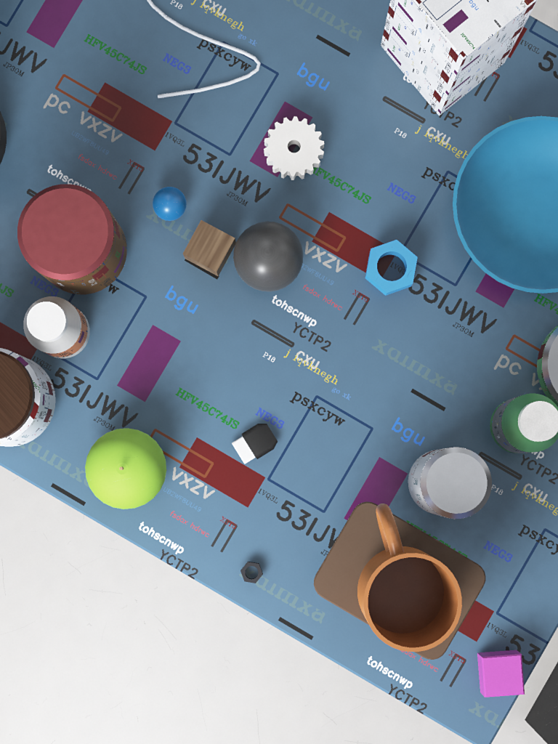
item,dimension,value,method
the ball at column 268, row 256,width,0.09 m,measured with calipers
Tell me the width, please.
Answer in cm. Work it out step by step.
Actual size ≈ 9.0 cm (from the question)
There's nothing to calculate: the width is 9.0 cm.
